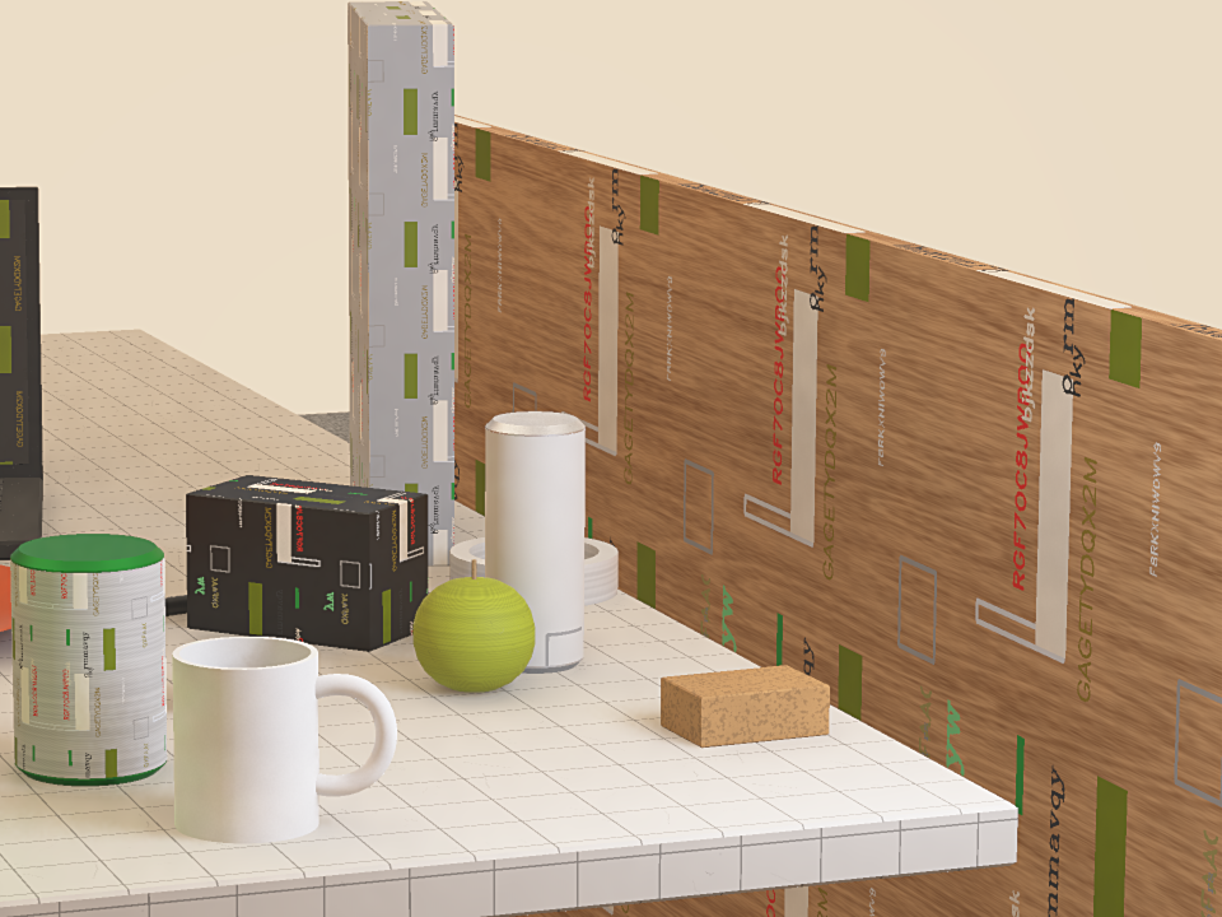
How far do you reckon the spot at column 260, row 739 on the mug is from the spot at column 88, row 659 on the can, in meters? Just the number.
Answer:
0.13
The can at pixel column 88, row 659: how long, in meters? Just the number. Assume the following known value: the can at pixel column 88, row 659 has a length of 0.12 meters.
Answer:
0.12
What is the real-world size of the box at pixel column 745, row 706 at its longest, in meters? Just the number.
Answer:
0.08
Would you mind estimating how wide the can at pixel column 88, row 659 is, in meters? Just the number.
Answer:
0.07
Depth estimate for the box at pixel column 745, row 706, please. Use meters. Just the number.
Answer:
2.01
